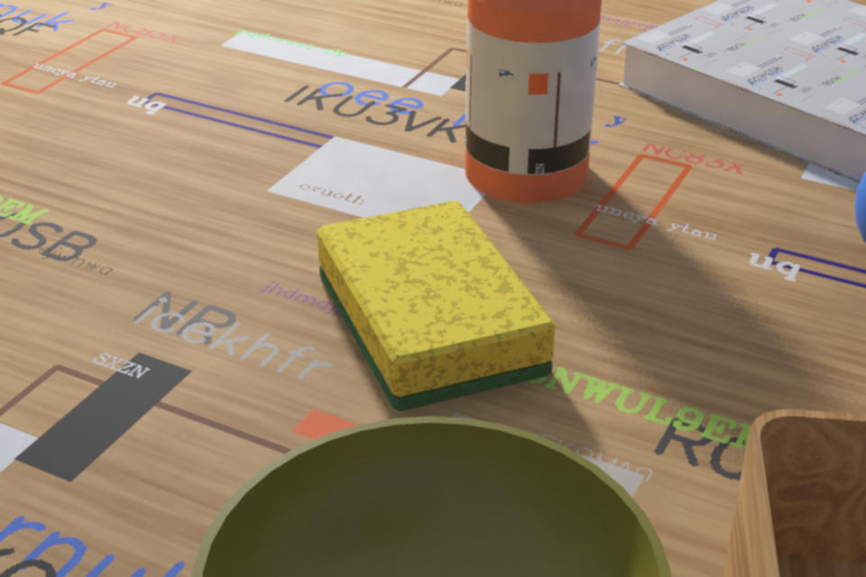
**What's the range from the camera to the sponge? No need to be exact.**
48 cm

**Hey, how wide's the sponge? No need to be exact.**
7 cm

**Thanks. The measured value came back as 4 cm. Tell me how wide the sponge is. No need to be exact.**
4 cm

